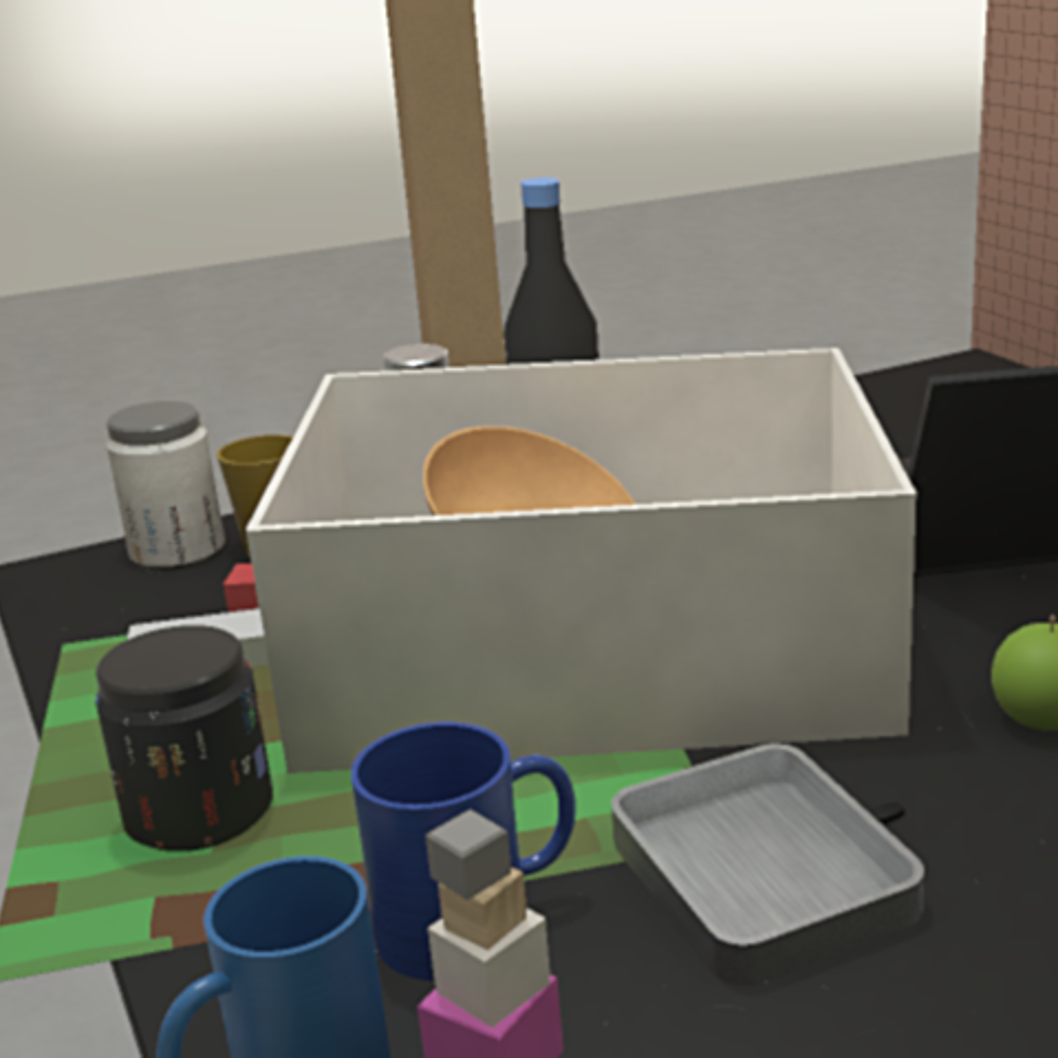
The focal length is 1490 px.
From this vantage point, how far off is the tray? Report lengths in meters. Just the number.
0.846
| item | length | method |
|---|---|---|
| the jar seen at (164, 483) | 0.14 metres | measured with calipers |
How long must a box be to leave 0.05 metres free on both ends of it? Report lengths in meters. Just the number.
0.24
